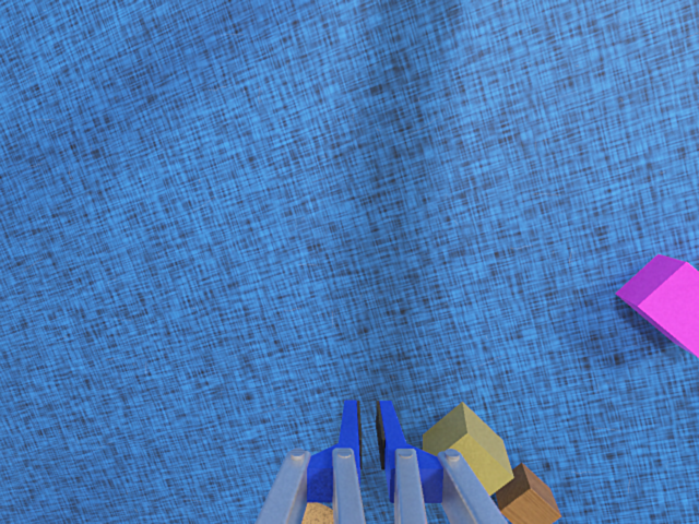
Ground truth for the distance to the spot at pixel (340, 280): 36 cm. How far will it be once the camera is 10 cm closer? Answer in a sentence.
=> That comes to 26 cm.
